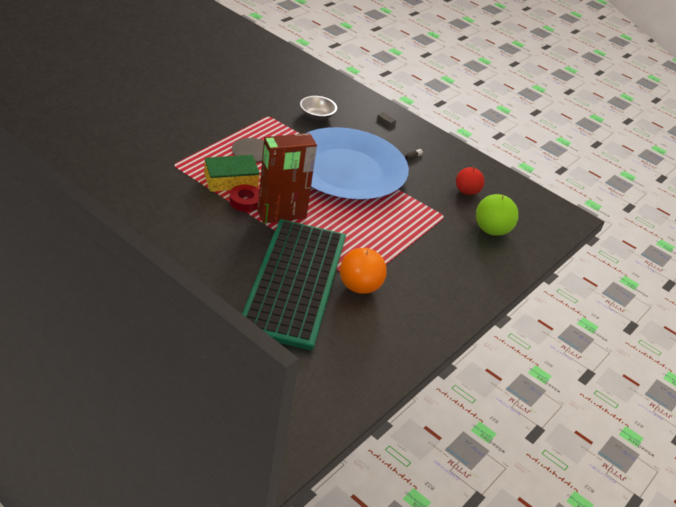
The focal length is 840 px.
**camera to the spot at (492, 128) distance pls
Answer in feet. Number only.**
11.8

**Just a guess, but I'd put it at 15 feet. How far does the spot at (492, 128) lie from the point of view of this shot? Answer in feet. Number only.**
11.8

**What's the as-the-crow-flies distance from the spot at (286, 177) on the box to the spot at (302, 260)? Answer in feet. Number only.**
0.5

